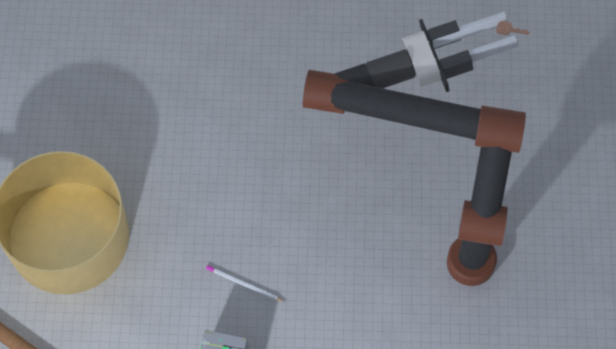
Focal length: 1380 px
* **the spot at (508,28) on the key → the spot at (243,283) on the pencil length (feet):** 1.9
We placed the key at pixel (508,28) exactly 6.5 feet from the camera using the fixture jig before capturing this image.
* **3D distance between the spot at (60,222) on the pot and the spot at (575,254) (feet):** 2.6
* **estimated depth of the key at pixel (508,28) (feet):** 6.5
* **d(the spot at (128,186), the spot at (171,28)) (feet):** 0.9
